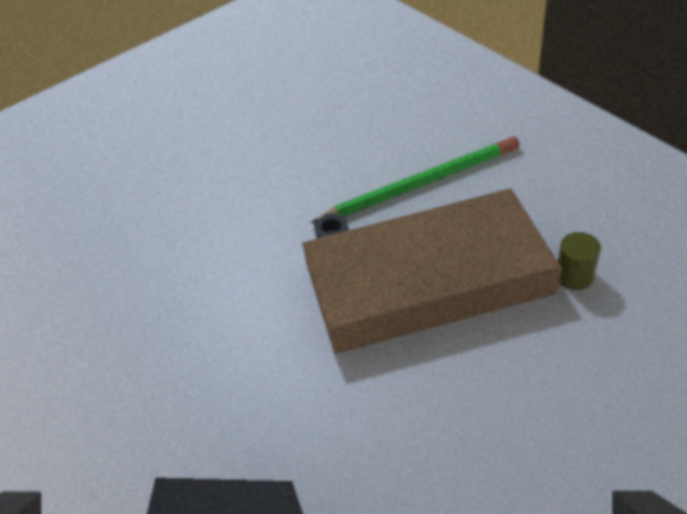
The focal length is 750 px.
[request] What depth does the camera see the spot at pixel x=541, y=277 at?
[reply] About 38.4 centimeters
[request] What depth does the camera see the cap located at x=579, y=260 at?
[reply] About 38.2 centimeters
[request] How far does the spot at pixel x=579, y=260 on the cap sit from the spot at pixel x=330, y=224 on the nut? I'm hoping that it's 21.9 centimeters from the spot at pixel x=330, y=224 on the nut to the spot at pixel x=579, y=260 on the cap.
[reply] About 14.3 centimeters
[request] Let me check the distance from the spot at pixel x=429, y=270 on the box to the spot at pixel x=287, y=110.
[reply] About 19.9 centimeters
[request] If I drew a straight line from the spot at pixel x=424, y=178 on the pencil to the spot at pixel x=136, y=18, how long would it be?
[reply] About 183.8 centimeters
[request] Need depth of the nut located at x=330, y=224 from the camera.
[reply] About 44.3 centimeters
